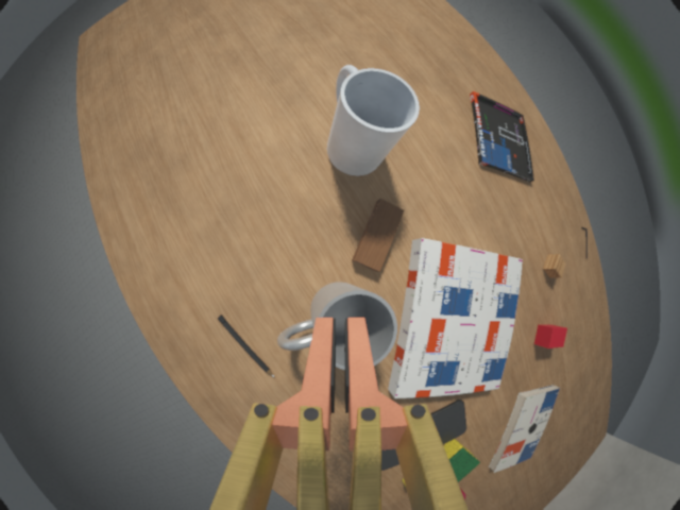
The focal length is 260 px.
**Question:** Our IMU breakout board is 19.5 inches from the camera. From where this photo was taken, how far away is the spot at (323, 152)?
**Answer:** 12 inches

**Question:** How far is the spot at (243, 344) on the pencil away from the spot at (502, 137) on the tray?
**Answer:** 19.4 inches

